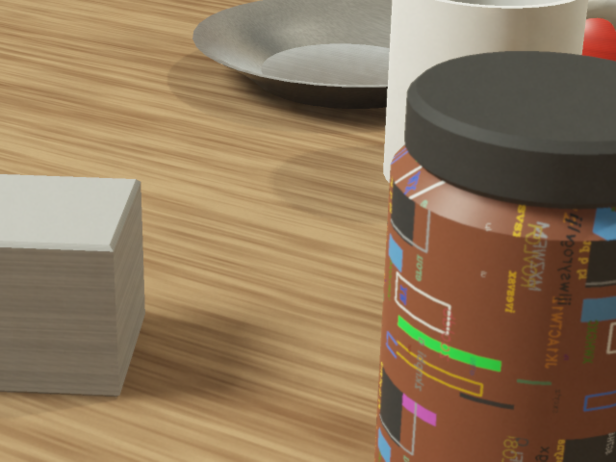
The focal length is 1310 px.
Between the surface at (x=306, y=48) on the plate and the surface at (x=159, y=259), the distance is 250 mm.
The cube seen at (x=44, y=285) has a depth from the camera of 376 mm.
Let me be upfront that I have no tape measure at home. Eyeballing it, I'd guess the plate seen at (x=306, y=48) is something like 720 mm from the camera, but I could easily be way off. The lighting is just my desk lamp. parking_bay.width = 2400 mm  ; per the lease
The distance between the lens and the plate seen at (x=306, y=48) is 696 mm.
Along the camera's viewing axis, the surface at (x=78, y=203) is 396 mm out.
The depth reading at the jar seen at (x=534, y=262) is 274 mm.
